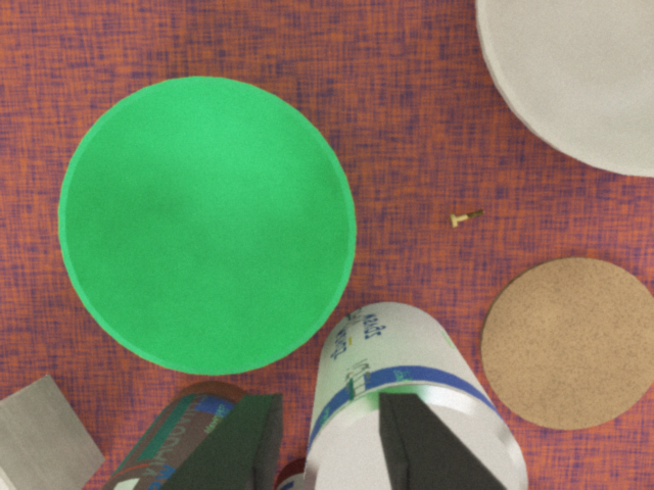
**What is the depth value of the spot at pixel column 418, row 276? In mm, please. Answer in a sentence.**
The spot at pixel column 418, row 276 is at a depth of 256 mm.

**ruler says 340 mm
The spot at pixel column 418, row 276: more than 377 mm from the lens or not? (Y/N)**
N

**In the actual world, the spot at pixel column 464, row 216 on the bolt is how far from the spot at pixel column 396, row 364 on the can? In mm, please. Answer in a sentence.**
A straight line from the spot at pixel column 464, row 216 on the bolt to the spot at pixel column 396, row 364 on the can would be 139 mm long.

